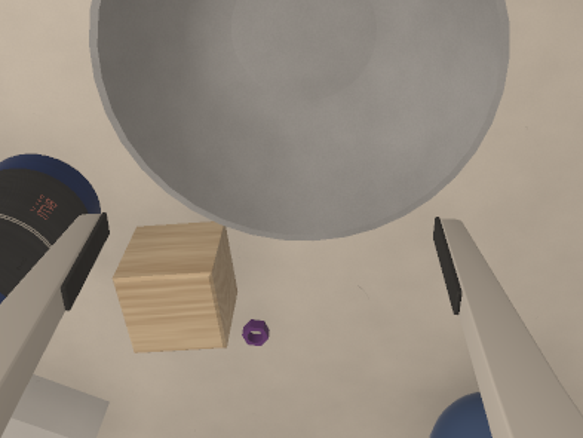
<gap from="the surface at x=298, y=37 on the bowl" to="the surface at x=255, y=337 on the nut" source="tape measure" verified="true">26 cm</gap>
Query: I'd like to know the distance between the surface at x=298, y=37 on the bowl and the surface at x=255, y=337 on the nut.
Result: The stated value is 26 cm.
